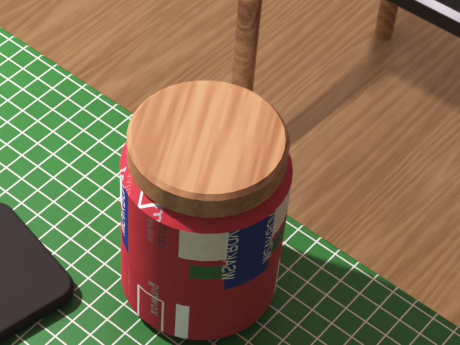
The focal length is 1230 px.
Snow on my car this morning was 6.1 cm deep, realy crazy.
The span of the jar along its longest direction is 12.3 cm.
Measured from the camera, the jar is 51 cm away.
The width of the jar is 7.4 cm.
